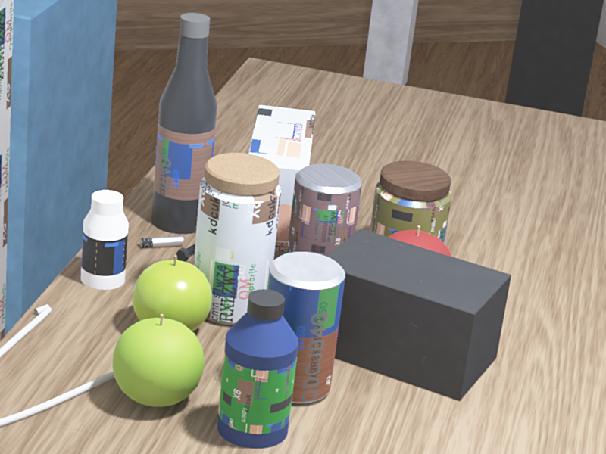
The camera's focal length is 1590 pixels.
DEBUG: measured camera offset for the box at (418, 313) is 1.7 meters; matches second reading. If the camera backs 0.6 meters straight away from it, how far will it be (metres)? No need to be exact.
2.3
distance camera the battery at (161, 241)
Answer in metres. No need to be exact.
2
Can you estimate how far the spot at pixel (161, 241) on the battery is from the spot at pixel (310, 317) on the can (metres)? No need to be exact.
0.4
